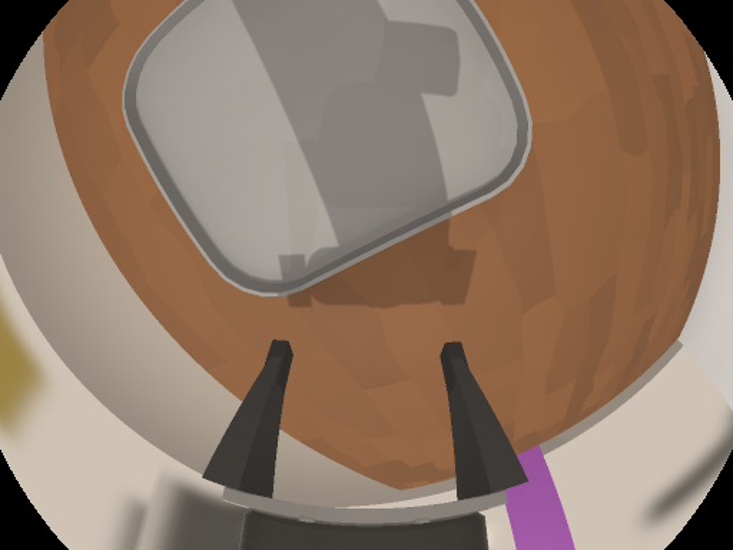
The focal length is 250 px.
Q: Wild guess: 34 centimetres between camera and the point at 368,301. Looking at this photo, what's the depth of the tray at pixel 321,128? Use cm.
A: about 10.1 centimetres
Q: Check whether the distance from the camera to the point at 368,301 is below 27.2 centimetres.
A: yes
